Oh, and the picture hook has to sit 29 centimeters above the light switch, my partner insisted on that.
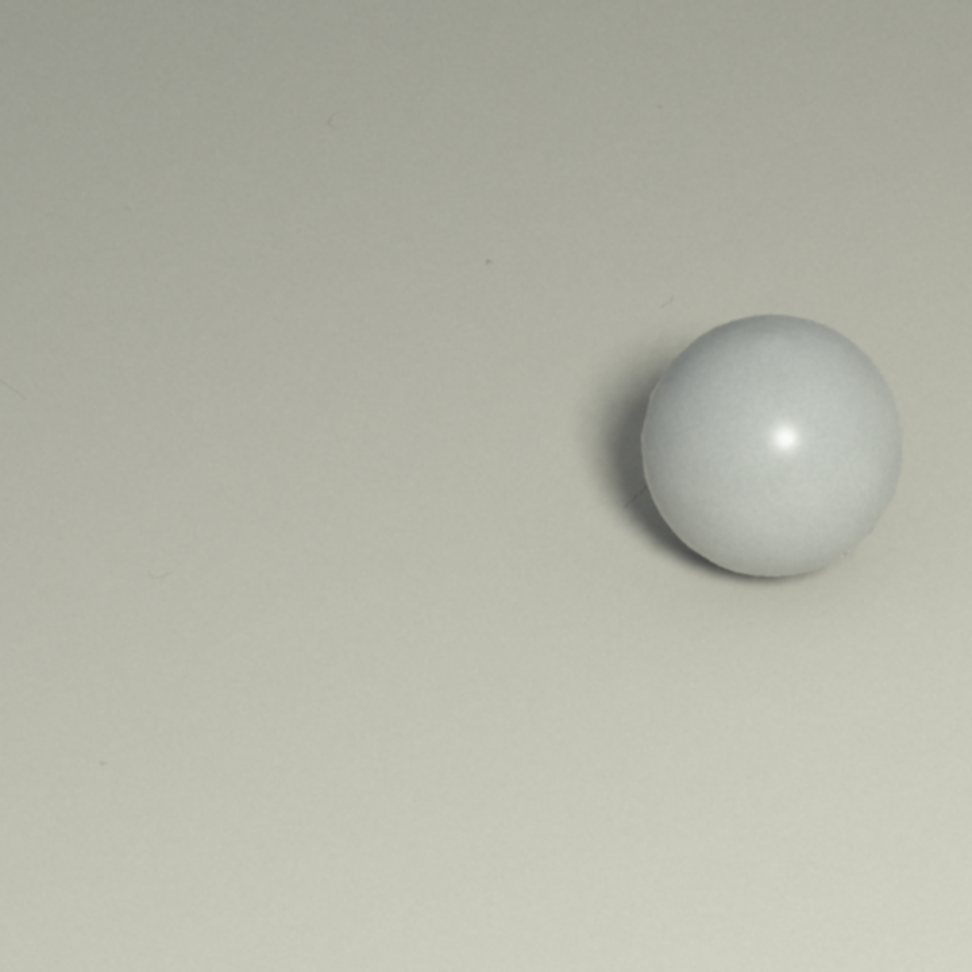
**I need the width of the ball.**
4.2 centimeters

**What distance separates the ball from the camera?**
72.8 centimeters

